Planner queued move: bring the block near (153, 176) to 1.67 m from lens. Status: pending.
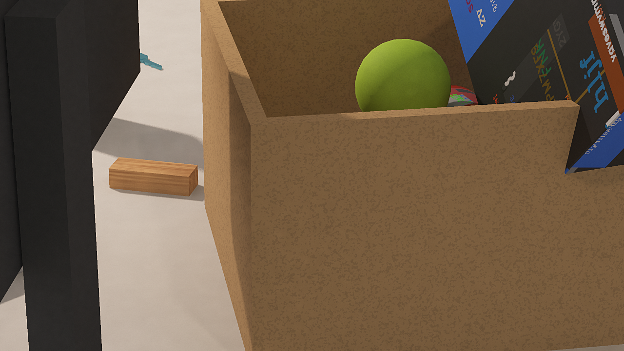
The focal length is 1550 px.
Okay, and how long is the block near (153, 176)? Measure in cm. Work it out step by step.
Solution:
Distance ≈ 123.6 cm
Endpoints: (109, 172), (197, 181)
Span in pixels = √((197 - 109)² + (181 - 172)²) = 88 px
Actual span = distance · span in pixels / focal length = 123.6 · 88 / 1550 = 7.0 cm
